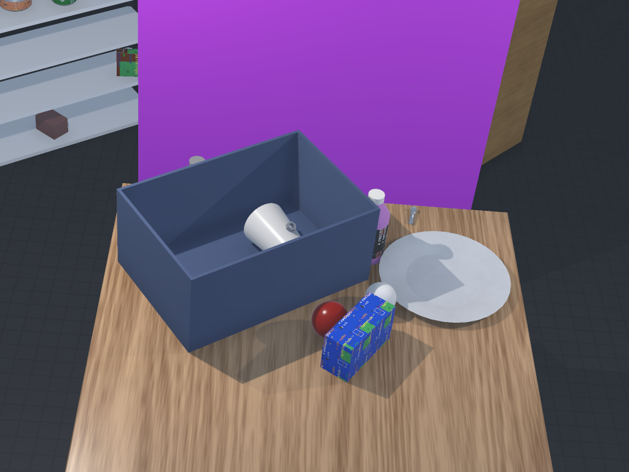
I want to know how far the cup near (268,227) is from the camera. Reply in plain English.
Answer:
That's 7.2 ft.
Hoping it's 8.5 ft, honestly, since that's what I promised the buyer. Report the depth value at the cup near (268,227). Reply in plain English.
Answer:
7.2 ft.
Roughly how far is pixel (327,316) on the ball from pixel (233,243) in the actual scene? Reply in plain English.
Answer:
Straight line: 1 ft.
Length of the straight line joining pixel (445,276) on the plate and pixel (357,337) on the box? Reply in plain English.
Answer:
I'd say 1 ft.
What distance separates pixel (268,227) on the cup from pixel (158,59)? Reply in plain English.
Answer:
2 ft or so.
